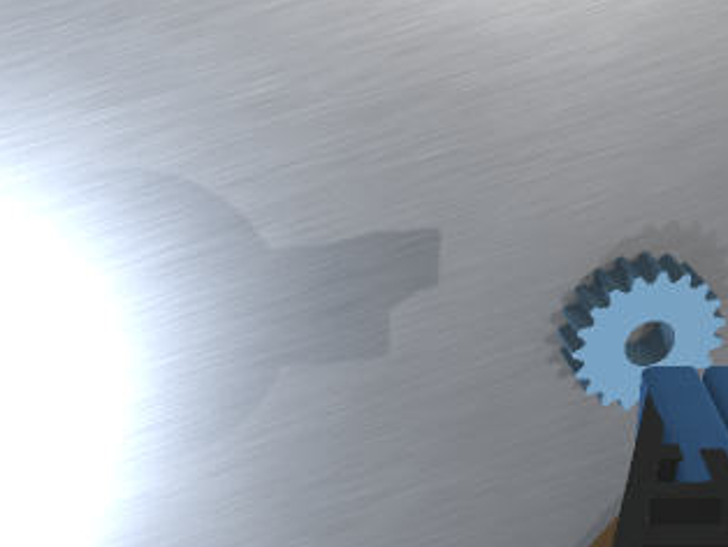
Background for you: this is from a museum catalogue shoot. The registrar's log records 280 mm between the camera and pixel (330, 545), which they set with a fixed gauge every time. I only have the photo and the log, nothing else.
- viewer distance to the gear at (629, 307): 240 mm
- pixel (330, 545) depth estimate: 280 mm
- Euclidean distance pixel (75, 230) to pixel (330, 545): 123 mm
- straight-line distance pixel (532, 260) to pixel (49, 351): 123 mm
